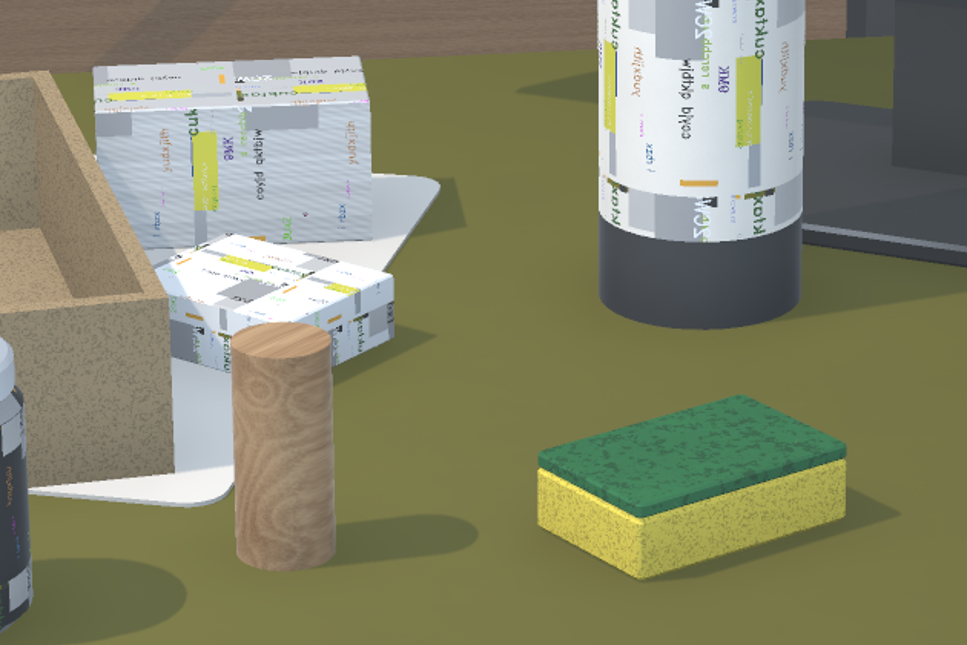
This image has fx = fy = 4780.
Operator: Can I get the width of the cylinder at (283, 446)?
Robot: 0.04 m
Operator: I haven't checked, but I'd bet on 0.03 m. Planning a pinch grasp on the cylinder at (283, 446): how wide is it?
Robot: 0.04 m
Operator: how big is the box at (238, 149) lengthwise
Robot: 0.12 m
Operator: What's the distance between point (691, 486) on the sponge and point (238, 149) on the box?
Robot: 0.4 m
